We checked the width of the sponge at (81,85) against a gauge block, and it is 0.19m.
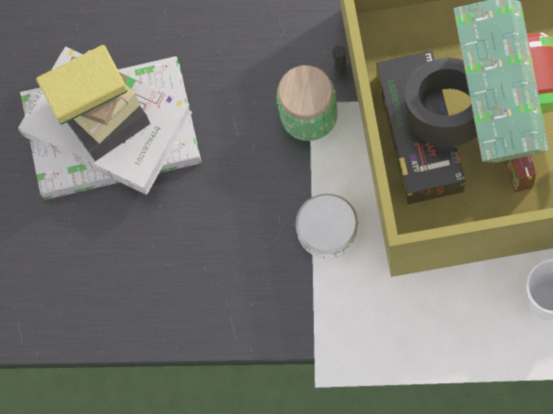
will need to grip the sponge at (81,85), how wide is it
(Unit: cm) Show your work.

True span ≈ 19.0 cm (your figure)
Answer: 19.0 cm
